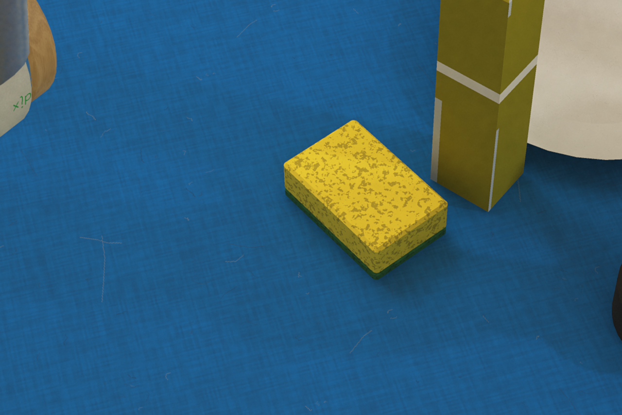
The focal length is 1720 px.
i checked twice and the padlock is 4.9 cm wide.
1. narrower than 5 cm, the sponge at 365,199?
no
